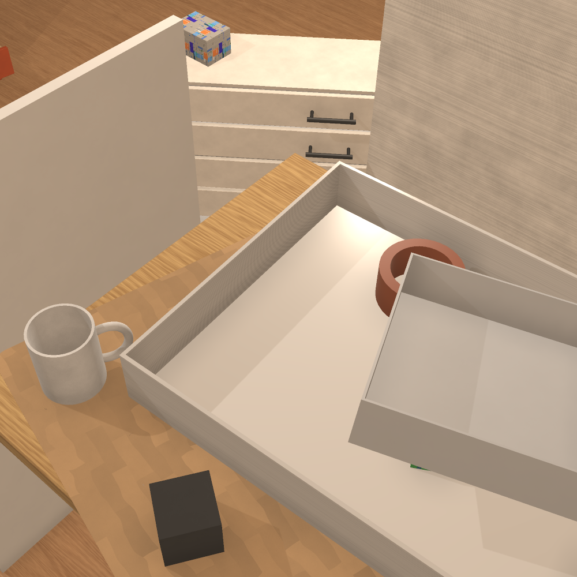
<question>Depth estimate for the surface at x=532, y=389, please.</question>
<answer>Maybe 0.841 m.</answer>
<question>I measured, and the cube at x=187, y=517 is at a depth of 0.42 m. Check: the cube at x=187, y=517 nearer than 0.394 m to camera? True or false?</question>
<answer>False</answer>
